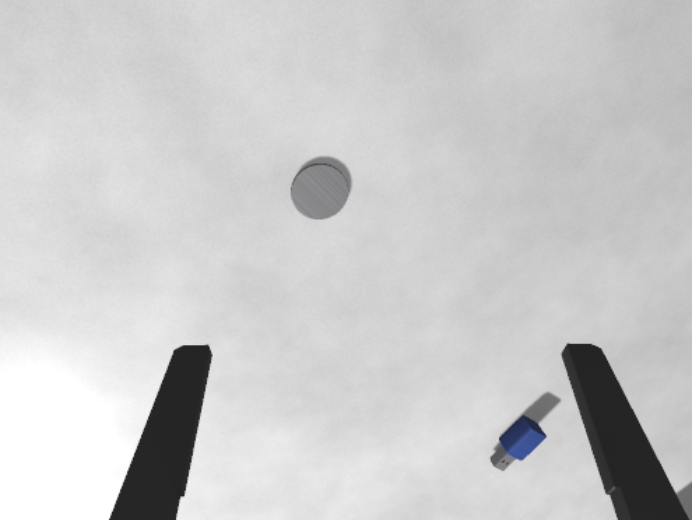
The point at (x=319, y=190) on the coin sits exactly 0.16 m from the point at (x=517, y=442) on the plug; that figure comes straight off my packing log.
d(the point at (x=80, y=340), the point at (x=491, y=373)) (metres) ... 0.17
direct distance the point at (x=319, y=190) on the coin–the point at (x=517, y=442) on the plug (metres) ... 0.16
